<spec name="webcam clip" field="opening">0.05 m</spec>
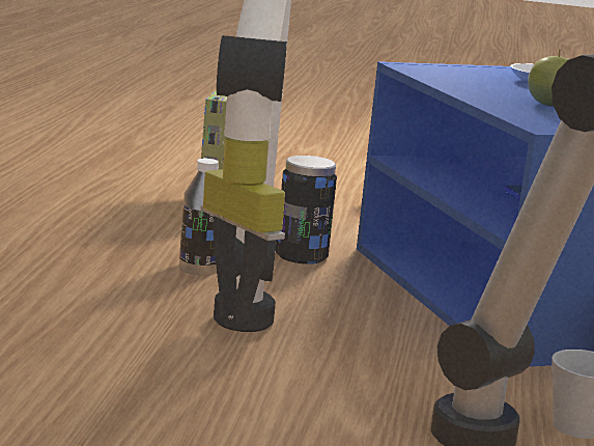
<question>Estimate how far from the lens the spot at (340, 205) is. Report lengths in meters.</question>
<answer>Its depth is about 2.24 m.</answer>
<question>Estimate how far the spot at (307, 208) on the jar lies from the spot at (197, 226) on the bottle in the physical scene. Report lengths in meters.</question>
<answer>Roughly 0.18 m in a straight line.</answer>
